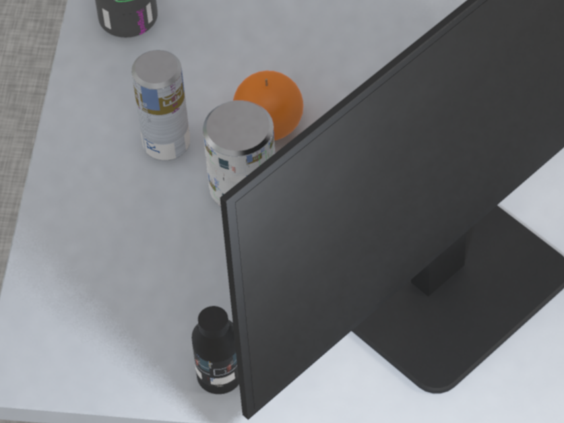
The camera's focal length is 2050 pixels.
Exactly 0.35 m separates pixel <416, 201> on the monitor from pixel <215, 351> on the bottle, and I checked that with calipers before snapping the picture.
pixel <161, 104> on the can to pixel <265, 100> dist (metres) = 0.16
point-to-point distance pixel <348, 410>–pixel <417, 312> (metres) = 0.18
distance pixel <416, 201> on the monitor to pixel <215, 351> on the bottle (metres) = 0.35
